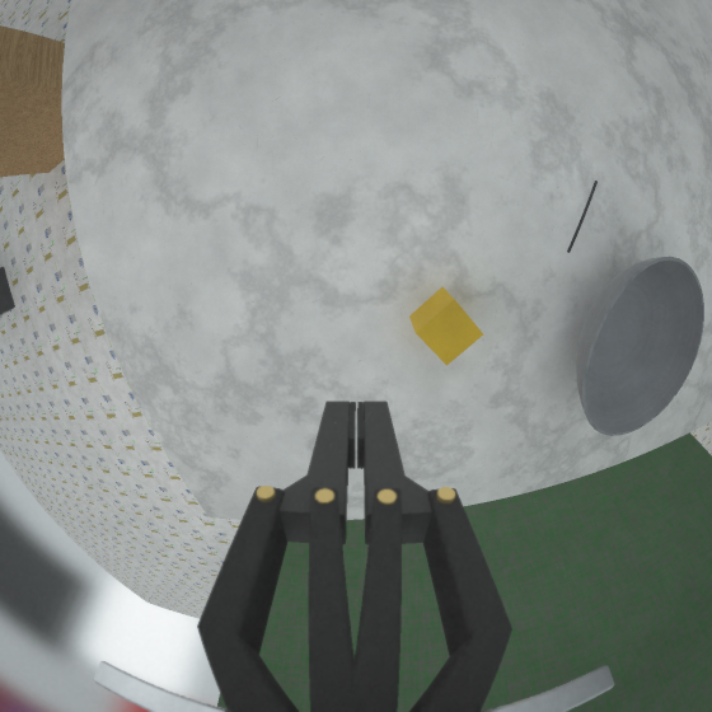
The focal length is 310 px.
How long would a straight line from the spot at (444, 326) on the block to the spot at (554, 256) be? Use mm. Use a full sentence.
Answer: Between the spot at (444, 326) on the block and the spot at (554, 256), the distance is 121 millimetres.
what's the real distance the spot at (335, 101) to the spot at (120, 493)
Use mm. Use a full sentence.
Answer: The Euclidean distance from the spot at (335, 101) to the spot at (120, 493) measures 2511 millimetres.
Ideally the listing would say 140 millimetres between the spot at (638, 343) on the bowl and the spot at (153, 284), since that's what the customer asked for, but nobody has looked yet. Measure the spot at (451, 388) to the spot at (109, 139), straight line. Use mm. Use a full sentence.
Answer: In the real scene, the spot at (451, 388) and the spot at (109, 139) are separated by 394 millimetres, point to point.
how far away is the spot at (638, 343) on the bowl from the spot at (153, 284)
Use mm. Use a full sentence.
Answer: Measured in 3D, the distance from the spot at (638, 343) on the bowl to the spot at (153, 284) is 485 millimetres.
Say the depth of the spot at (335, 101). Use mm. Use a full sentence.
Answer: Along the camera's viewing axis, the spot at (335, 101) is 172 millimetres out.
